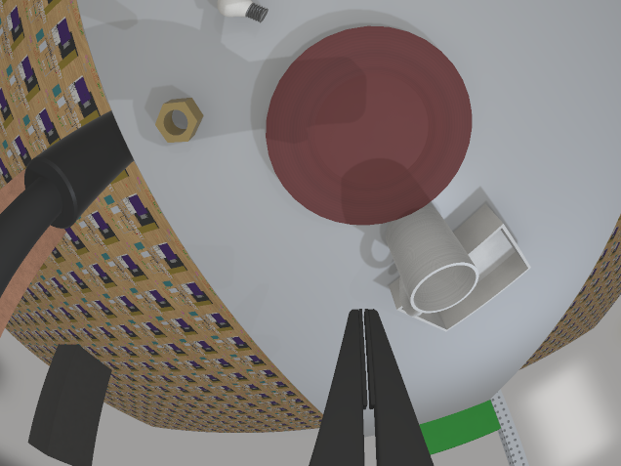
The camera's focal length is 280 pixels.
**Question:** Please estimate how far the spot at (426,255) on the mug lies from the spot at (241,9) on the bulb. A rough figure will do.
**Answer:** Estimated: 23 centimetres.

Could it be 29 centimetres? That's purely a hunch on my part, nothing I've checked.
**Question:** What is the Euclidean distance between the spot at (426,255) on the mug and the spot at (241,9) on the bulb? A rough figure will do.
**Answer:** 23 centimetres

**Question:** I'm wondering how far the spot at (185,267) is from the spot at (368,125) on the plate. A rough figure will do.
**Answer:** My estimate is 131 centimetres.

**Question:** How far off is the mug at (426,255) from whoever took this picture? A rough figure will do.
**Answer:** Its depth is about 22 centimetres.

